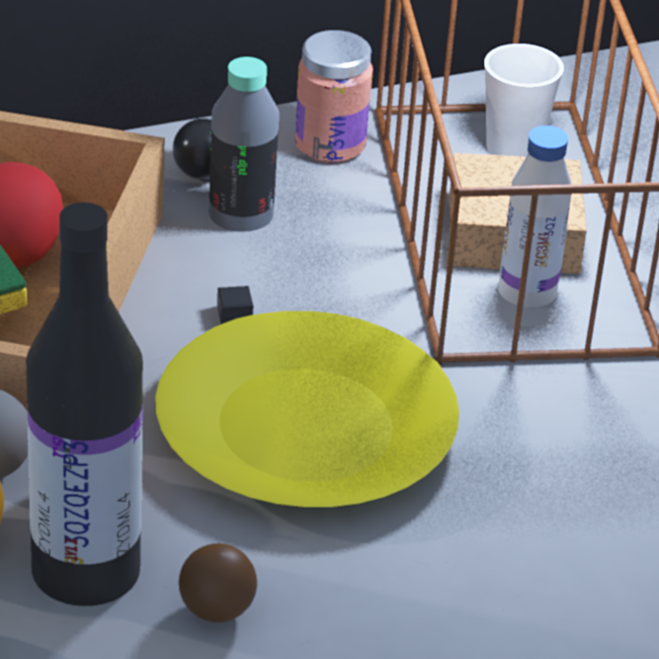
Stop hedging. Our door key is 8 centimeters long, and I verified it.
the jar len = 11 centimeters
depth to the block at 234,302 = 190 centimeters
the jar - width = 6 centimeters
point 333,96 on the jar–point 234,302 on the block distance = 24 centimeters
